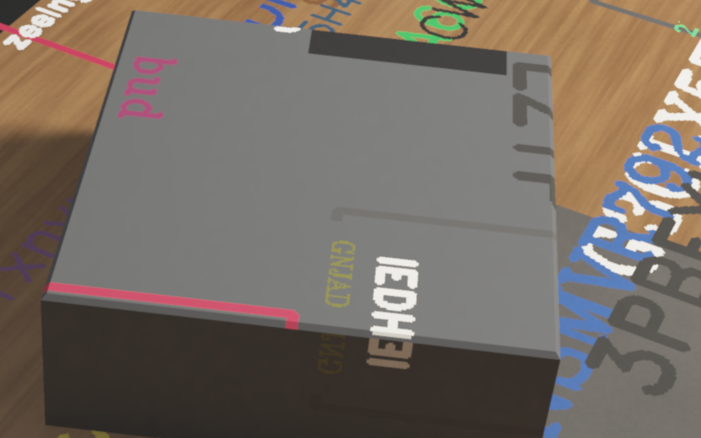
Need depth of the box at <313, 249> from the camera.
10.7 inches
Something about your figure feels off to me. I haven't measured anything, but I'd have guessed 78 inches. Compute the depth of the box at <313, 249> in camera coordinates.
10.7 inches
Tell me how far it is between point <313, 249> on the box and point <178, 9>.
4.6 inches
